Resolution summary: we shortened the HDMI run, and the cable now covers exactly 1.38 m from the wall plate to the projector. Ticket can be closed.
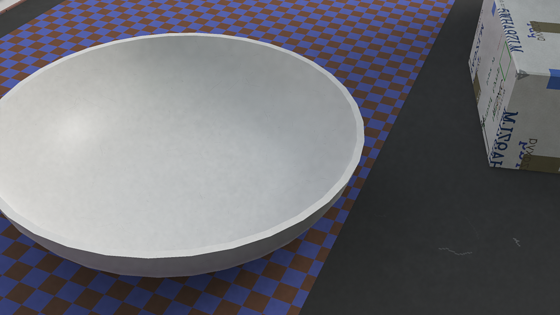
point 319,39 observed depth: 0.41 m
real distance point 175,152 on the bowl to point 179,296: 0.09 m
